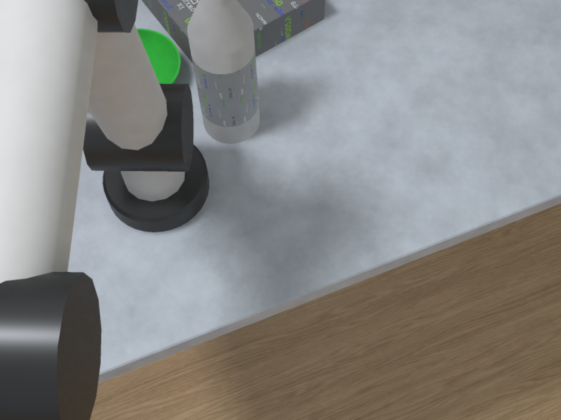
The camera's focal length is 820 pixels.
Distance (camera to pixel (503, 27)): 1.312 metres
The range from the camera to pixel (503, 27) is 1.312 metres.
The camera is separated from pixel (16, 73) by 0.584 metres.
